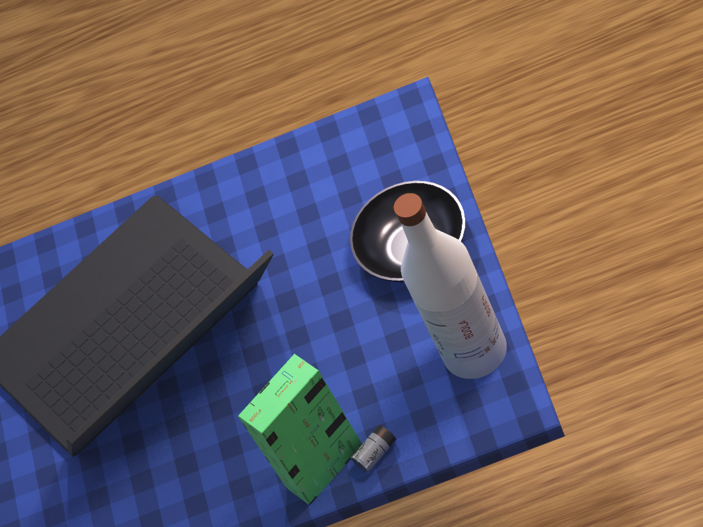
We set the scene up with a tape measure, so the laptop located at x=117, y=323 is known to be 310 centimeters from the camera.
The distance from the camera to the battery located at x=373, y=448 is 284 centimeters.
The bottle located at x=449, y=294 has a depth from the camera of 271 centimeters.
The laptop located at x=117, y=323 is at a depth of 310 centimeters.
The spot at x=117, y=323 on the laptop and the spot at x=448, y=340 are 57 centimeters apart.
